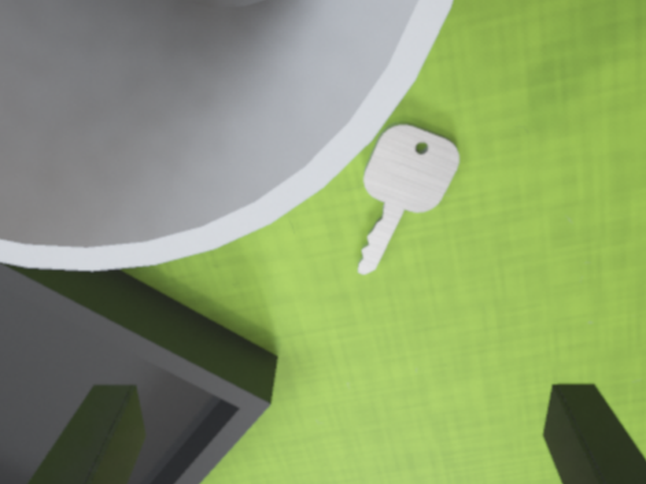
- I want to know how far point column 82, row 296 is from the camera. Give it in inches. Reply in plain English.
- Around 6.9 inches.
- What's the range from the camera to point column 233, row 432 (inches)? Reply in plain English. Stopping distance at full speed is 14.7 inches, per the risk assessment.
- 7.7 inches, roughly.
